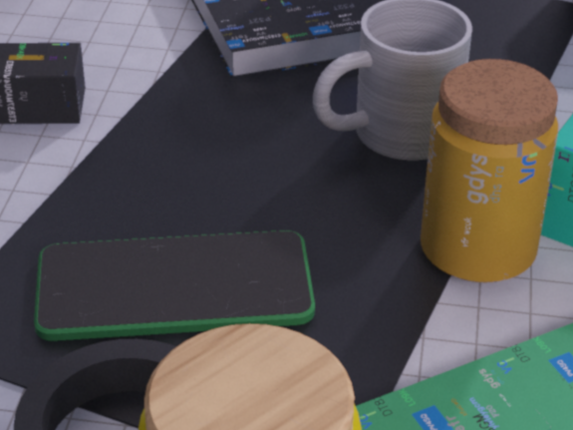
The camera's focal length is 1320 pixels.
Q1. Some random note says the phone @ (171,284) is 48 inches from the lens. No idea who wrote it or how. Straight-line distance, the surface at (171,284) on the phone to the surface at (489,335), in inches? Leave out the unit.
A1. 6.9

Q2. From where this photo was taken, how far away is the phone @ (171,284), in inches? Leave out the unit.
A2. 28.6

